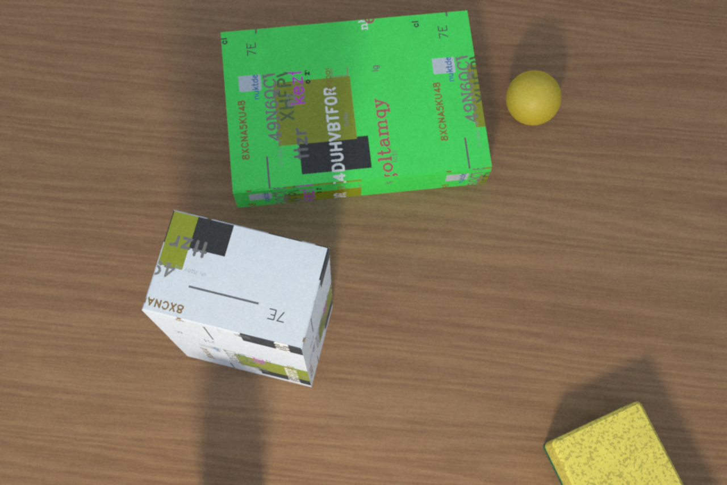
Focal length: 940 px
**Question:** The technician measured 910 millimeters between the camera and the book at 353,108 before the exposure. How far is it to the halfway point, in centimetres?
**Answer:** 45.5cm.

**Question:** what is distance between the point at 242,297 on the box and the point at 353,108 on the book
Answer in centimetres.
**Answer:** 29.2cm.

